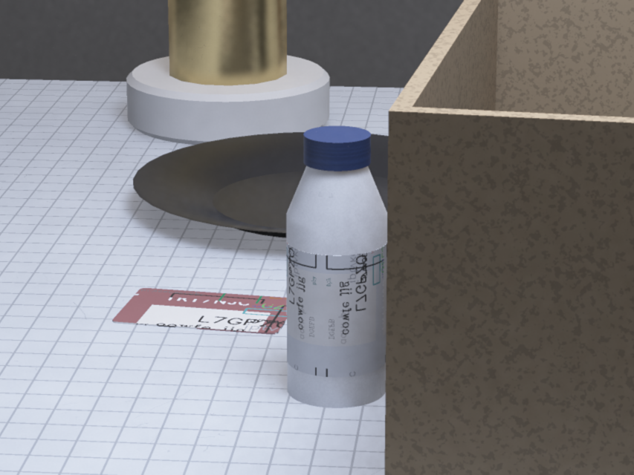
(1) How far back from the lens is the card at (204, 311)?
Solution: 107.3cm
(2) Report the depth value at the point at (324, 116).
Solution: 142.4cm
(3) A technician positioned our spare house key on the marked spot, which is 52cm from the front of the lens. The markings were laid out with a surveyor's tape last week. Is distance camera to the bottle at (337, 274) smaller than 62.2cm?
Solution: no
